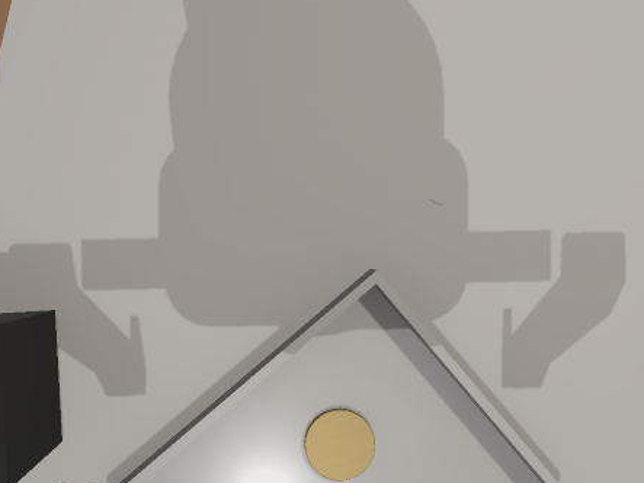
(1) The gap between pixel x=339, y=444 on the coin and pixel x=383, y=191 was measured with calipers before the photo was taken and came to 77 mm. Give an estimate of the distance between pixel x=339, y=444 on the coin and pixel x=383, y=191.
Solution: 77 mm
